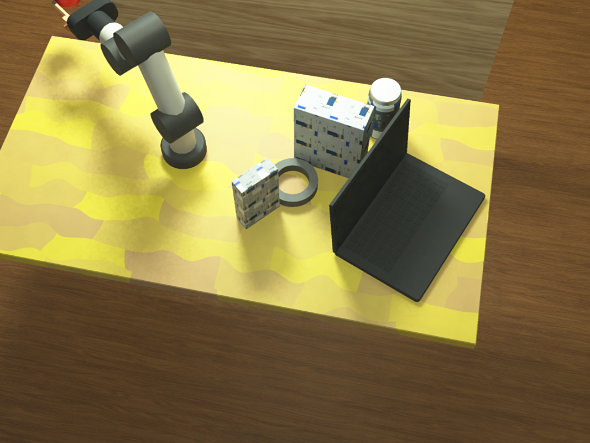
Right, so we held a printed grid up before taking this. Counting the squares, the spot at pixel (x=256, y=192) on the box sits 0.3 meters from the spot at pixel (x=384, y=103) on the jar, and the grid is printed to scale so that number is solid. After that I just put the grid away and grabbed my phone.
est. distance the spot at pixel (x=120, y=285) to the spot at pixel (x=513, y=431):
1.1 meters
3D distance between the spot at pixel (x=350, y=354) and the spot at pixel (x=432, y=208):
0.6 meters
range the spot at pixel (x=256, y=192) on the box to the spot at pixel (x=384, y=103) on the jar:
0.3 meters
